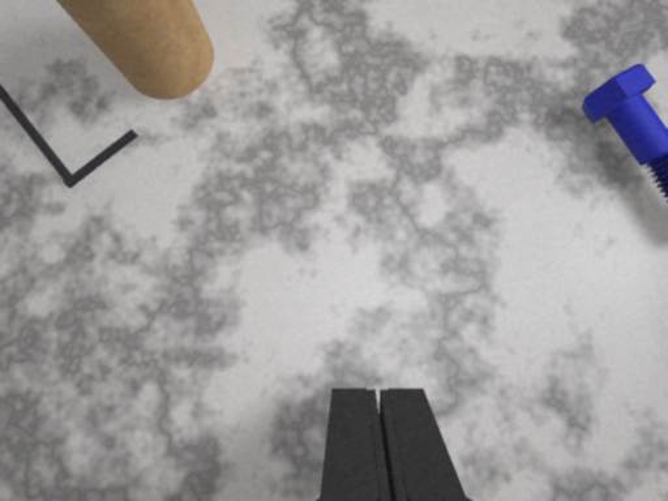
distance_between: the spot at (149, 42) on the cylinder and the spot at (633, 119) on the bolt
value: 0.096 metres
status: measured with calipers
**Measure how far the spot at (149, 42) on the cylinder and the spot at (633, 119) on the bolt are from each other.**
0.096 metres

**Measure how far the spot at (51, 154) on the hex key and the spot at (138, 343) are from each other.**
Straight line: 0.046 metres.

